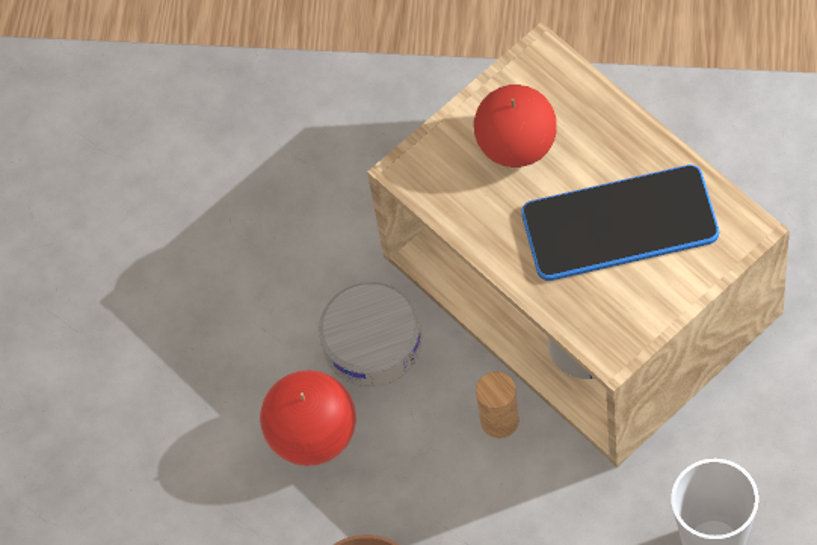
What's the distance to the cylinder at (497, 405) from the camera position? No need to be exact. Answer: 2.4 m.
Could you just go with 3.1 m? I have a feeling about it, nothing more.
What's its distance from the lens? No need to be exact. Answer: 2.4 m.
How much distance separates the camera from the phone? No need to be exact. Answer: 2.4 m.
